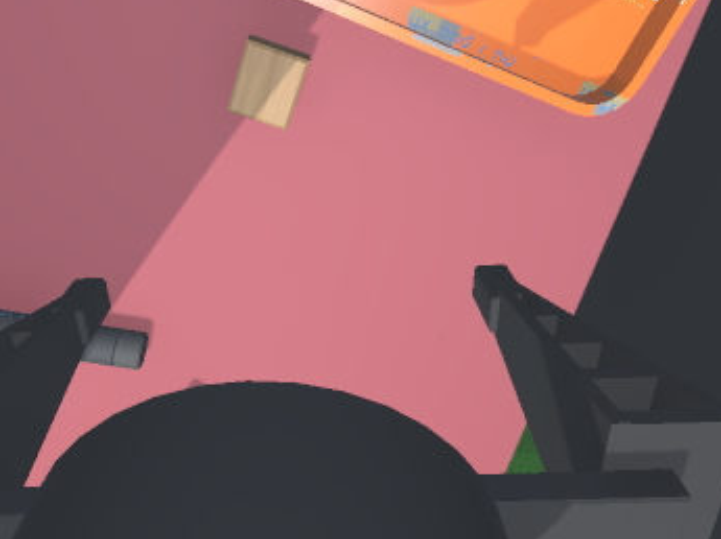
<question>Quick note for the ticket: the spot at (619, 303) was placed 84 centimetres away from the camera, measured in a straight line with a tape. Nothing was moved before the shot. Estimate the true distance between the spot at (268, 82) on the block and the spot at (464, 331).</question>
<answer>about 16 centimetres</answer>
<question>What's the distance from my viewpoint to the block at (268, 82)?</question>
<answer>about 21.2 centimetres</answer>
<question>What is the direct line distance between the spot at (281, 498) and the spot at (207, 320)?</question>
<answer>about 23.8 centimetres</answer>
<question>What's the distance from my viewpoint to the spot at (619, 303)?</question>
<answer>84 centimetres</answer>
